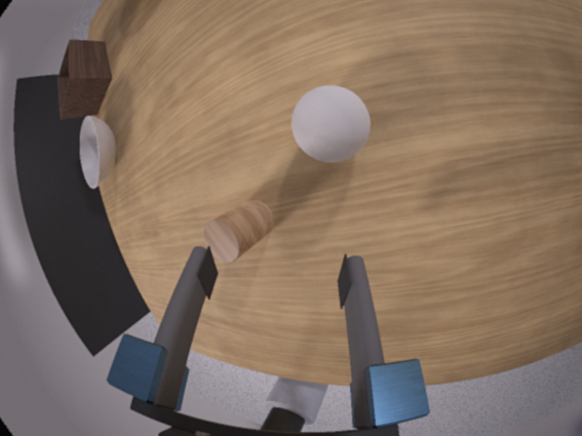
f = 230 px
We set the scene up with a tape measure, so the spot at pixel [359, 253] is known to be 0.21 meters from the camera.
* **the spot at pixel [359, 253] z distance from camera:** 0.21 meters
